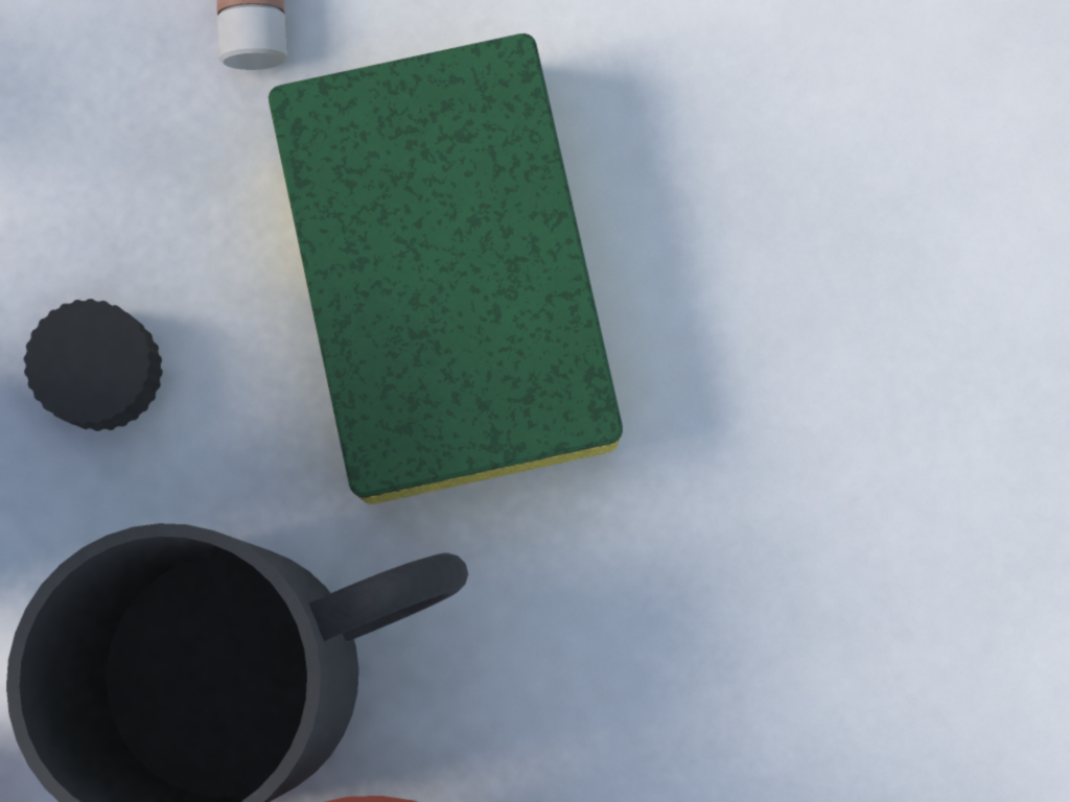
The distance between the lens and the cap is 566 mm.
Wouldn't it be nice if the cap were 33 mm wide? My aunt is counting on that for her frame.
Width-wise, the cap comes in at 36 mm.
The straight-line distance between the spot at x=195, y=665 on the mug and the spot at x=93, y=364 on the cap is 86 mm.
